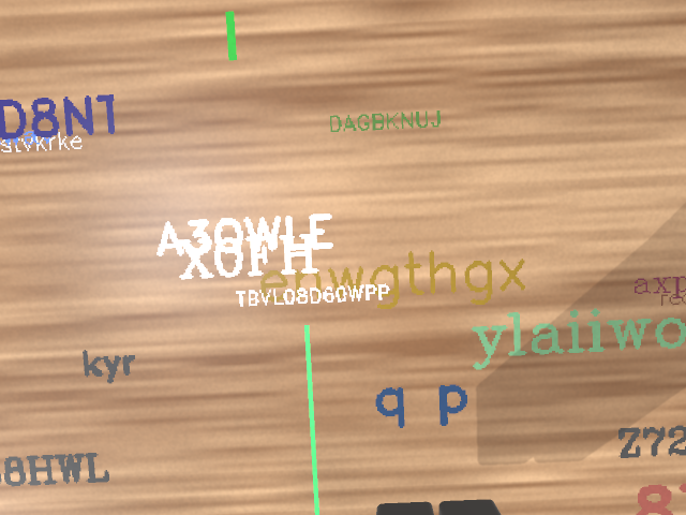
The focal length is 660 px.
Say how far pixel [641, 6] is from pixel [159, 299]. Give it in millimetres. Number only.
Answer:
104
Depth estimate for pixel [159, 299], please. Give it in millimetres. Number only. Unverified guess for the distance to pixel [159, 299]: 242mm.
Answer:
126
